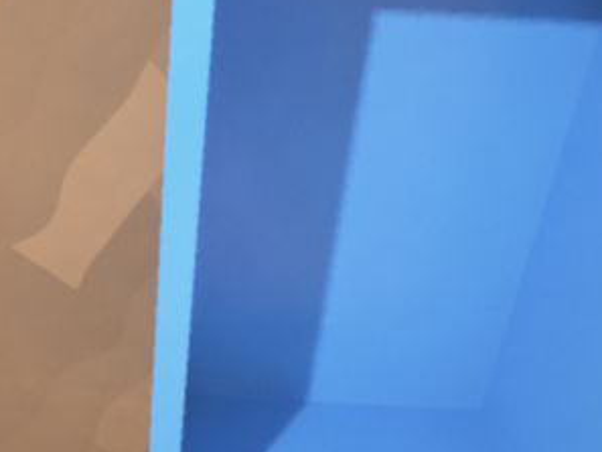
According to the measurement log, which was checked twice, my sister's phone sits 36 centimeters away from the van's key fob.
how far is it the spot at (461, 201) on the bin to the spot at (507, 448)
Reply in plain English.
Taking depth into account, the spot at (461, 201) on the bin and the spot at (507, 448) are 9.2 centimeters apart.

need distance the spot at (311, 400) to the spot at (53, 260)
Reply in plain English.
The segment joining the spot at (311, 400) and the spot at (53, 260) has a length of 11.4 centimeters.

